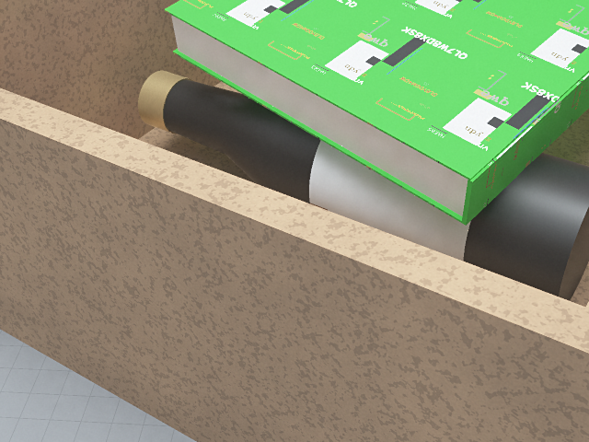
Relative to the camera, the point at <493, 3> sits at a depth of 14 inches.
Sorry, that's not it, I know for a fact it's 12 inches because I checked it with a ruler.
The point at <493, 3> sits 12 inches from the camera.
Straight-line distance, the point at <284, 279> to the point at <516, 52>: 6 inches.
